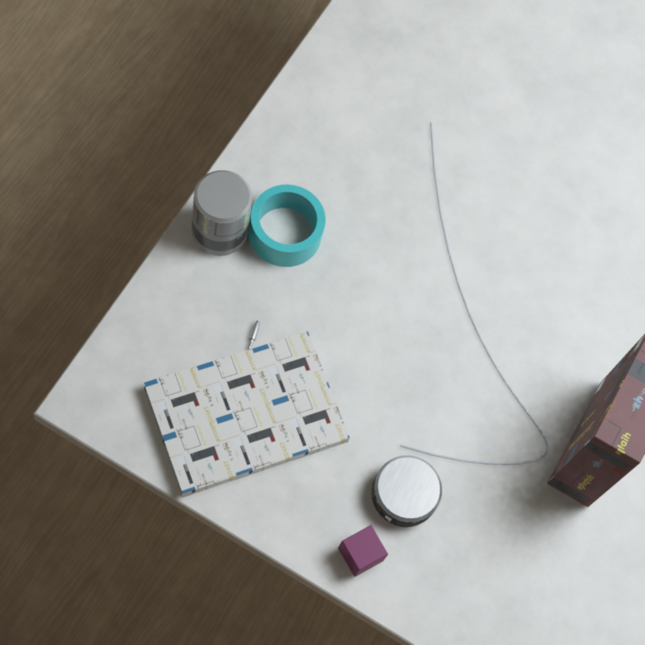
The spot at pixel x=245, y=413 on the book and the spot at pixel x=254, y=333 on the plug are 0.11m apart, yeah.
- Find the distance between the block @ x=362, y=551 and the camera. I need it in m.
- 1.64m.
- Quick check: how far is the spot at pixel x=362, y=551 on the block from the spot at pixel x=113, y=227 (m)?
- 1.11m.
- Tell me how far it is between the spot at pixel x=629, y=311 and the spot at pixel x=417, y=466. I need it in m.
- 0.37m.
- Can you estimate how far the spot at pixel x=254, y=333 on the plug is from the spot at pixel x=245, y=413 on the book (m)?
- 0.11m.
